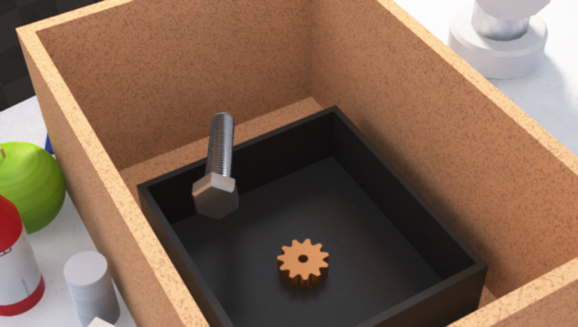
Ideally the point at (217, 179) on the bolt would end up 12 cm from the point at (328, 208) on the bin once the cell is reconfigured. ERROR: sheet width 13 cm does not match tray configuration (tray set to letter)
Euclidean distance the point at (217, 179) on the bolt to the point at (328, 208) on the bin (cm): 13
